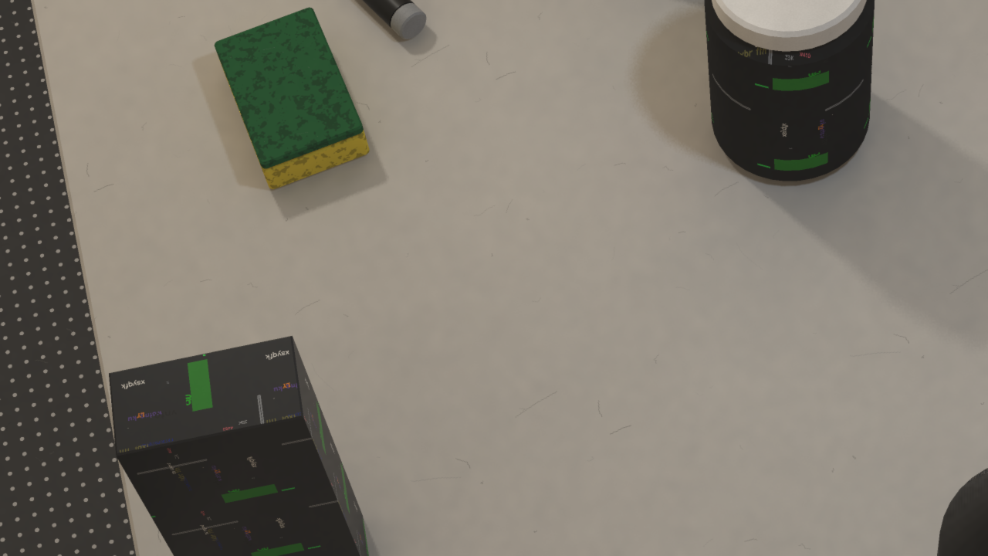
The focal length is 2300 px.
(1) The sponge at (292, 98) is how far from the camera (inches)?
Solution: Its depth is about 47.9 inches.
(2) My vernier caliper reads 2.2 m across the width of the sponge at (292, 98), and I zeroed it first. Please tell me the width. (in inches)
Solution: About 2.2 inches, going by the photo. Is 2.2 m a typo?
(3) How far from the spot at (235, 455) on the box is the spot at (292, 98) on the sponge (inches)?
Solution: ~12.1 inches
